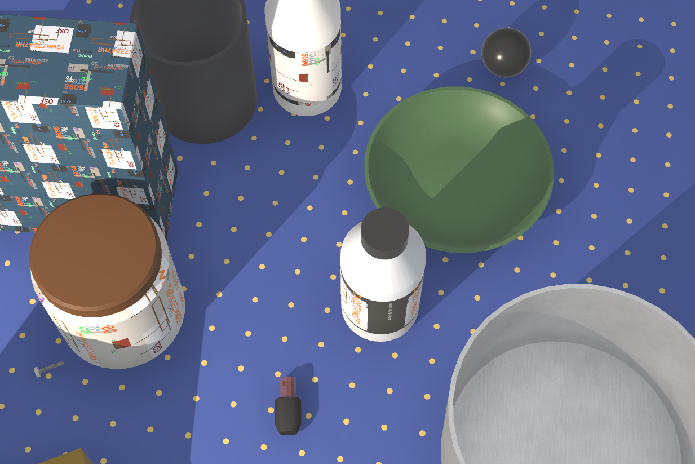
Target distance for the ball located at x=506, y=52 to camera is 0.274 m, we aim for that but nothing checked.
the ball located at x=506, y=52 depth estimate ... 0.88 m
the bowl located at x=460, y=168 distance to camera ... 0.872 m
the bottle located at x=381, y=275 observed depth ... 0.729 m
